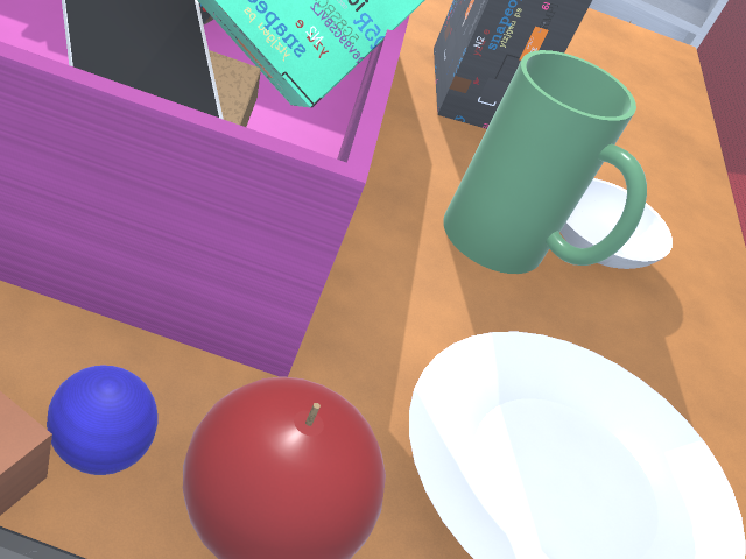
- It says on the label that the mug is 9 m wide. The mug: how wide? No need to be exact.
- I think there's been a mix-up: it looks like 9 centimeters, not 9 m.
